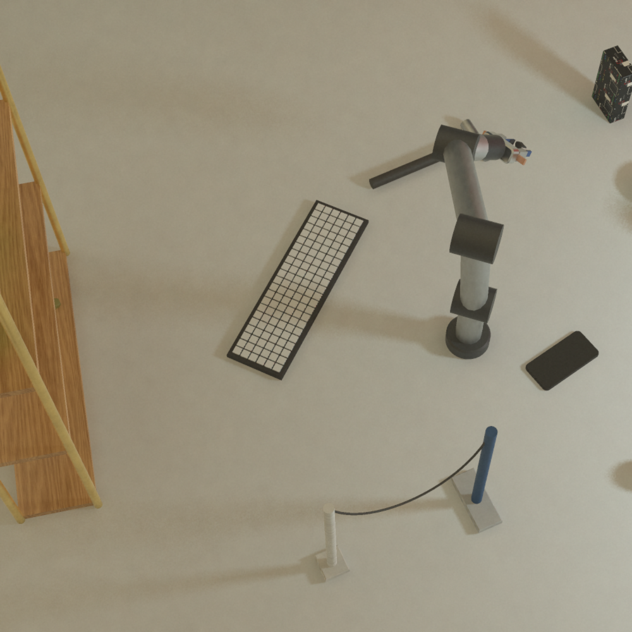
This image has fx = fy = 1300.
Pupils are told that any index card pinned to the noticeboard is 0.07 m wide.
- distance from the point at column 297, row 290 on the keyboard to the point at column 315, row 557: 0.6 m.
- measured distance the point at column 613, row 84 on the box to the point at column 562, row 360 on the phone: 0.67 m.
